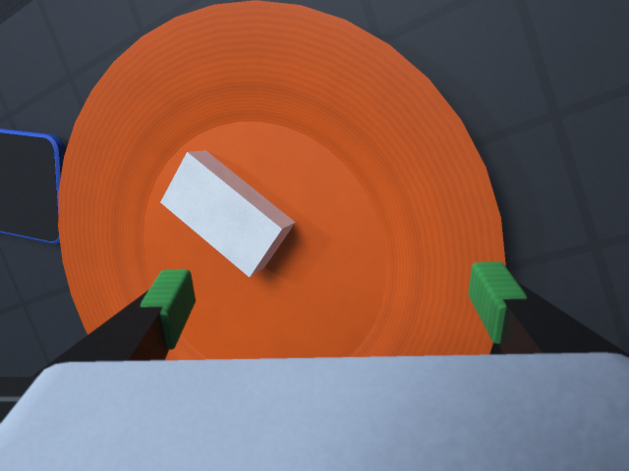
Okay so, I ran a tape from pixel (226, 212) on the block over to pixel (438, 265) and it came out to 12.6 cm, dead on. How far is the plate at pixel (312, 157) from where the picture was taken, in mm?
271 millimeters.
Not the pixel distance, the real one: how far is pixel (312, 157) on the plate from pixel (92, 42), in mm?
175 millimeters.
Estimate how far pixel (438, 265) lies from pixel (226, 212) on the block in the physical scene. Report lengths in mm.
126 millimeters.
